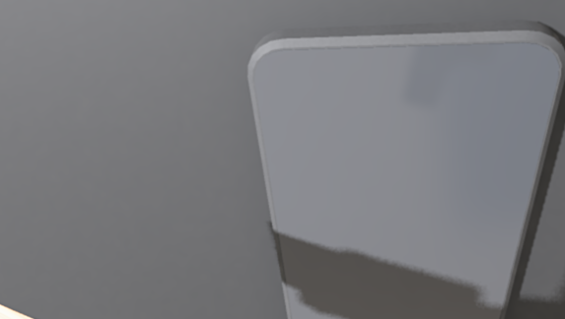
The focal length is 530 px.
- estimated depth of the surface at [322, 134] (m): 0.133
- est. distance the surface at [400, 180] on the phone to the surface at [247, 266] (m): 0.07
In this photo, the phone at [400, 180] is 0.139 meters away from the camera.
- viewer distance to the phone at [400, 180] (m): 0.139
